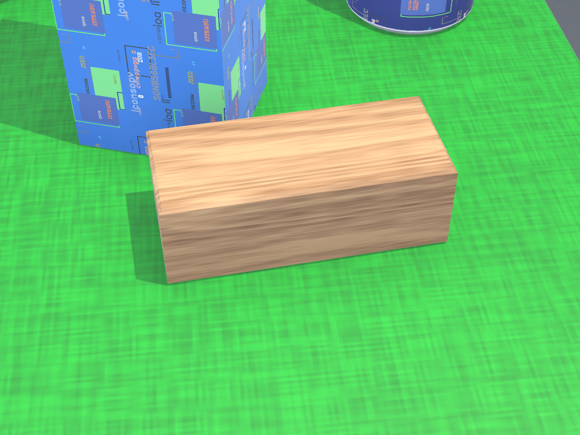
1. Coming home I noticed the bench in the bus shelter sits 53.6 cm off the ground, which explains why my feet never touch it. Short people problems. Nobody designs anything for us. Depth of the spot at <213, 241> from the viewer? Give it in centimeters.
39.3 cm
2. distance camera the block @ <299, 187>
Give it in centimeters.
38.6 cm
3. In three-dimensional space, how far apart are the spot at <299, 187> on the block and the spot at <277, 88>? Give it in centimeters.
13.2 cm
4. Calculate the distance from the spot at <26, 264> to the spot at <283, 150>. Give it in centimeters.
12.1 cm
